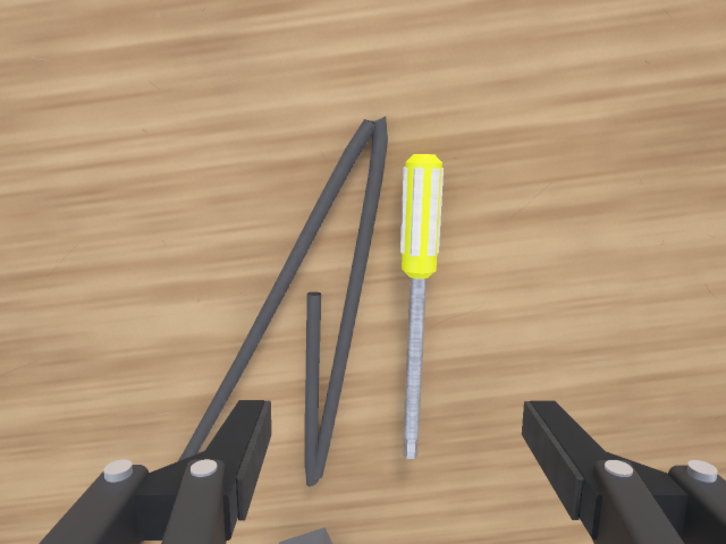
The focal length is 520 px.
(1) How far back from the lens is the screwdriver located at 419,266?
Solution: 20.5 cm.
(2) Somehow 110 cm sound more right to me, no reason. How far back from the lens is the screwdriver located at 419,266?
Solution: 20.5 cm.
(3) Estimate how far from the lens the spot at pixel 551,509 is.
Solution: 24.9 cm.
